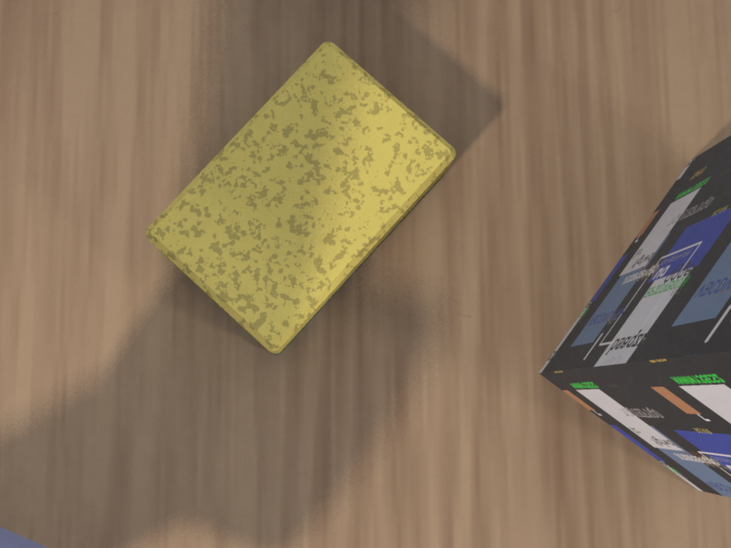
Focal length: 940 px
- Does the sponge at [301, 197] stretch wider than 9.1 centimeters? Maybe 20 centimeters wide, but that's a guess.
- Nope
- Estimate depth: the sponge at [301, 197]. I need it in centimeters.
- Close to 29.5 centimeters.
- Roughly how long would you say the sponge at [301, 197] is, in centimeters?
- Looks like 8.6 centimeters.
